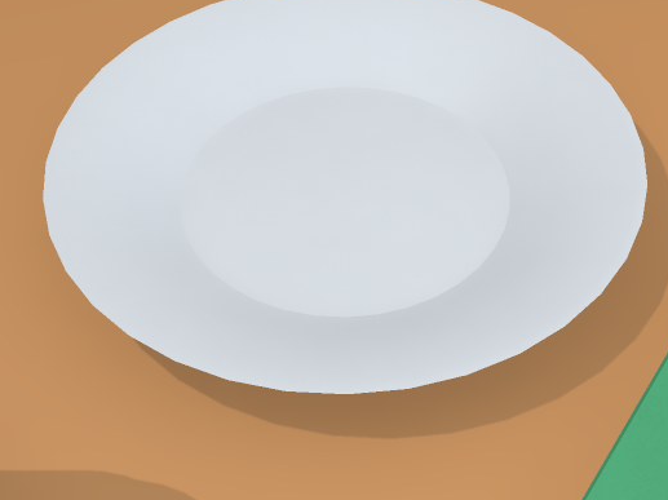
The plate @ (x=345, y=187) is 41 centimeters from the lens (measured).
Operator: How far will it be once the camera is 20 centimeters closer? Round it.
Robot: 21 centimeters.
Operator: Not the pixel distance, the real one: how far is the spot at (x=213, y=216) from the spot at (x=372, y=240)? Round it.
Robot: 5 centimeters.
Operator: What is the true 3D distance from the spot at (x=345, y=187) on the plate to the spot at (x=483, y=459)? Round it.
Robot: 10 centimeters.
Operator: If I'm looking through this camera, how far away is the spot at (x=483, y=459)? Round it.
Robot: 35 centimeters.
